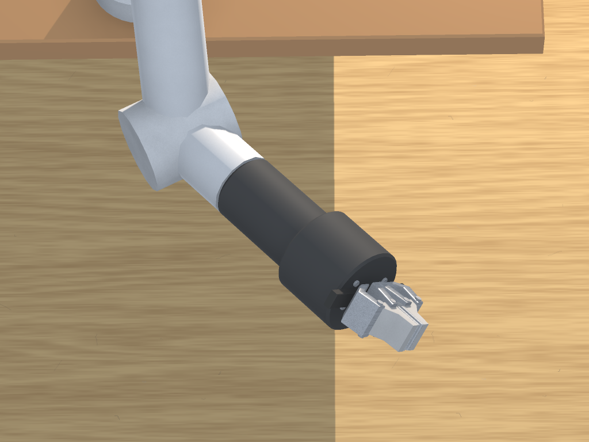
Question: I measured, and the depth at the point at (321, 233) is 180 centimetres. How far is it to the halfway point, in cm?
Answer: 90 centimetres

